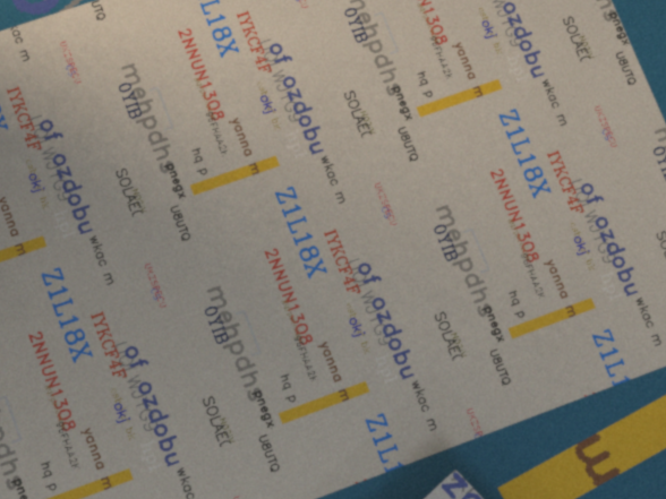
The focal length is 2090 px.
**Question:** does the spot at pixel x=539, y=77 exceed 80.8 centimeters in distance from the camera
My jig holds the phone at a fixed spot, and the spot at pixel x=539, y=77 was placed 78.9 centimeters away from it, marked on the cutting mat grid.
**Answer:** no

